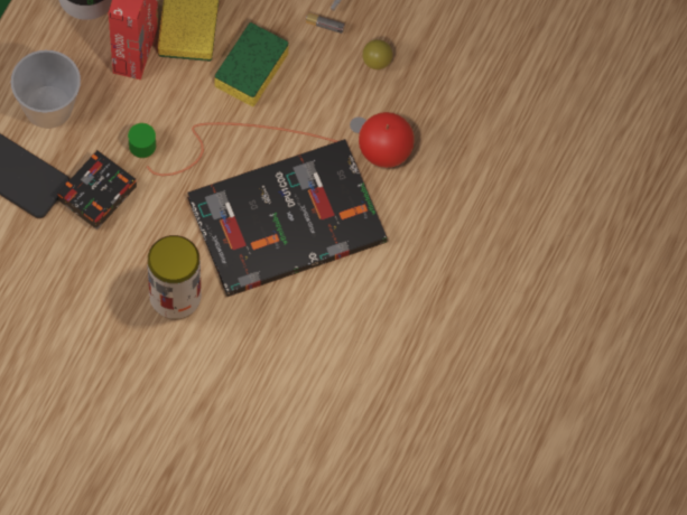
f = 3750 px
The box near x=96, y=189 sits 15.7 feet from the camera.
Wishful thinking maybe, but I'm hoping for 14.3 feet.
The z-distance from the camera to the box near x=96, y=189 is 15.7 feet.
